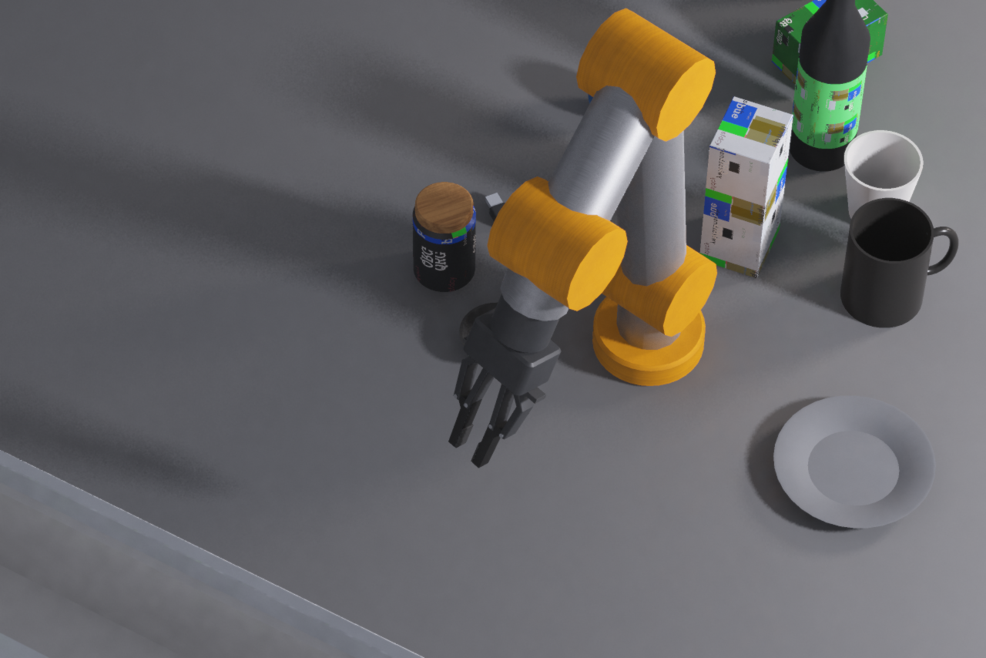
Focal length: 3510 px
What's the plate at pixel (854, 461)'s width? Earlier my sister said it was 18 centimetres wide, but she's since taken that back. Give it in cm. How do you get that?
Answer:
Distance ≈ 372.6 cm
Edge pixels: (774, 461), (934, 461)
Span in the image = 934 − 774 = 160 px
Physical span = distance × span in the image ÷ focal length = 372.6 × 160 ÷ 3510 = 17.0 cm
